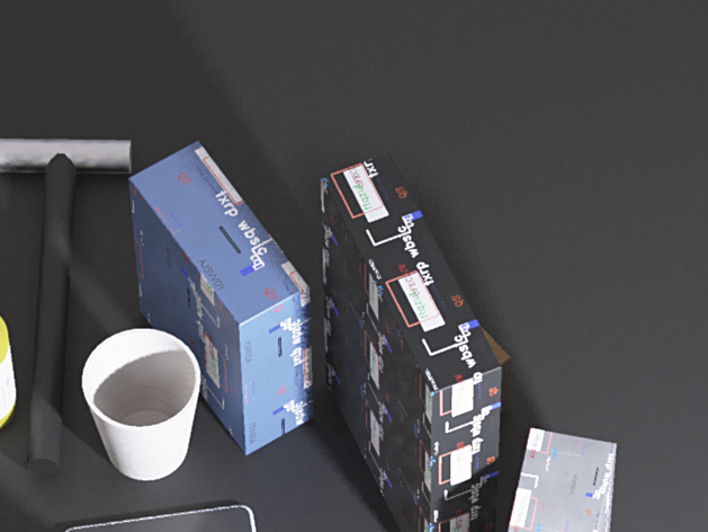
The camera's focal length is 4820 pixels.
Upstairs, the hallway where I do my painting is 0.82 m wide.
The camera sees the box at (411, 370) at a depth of 3.46 m.
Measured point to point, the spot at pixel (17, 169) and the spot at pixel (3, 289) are 0.11 m apart.
